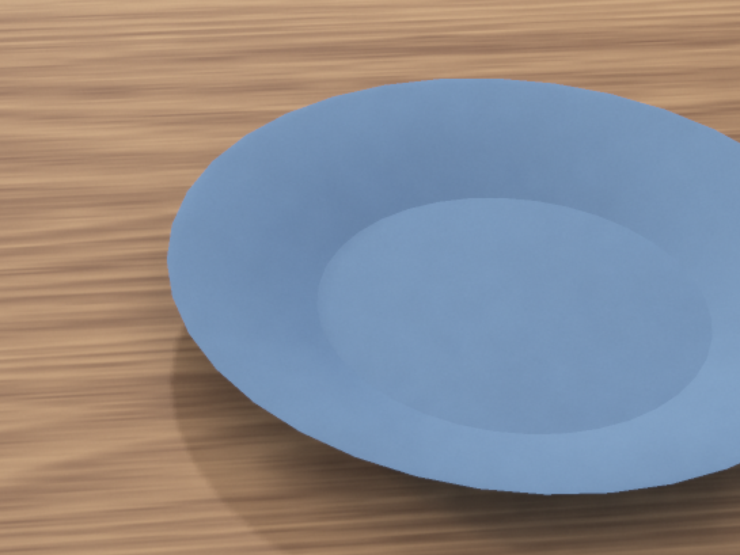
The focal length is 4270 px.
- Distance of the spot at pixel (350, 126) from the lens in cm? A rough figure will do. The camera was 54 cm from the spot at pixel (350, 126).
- 54 cm
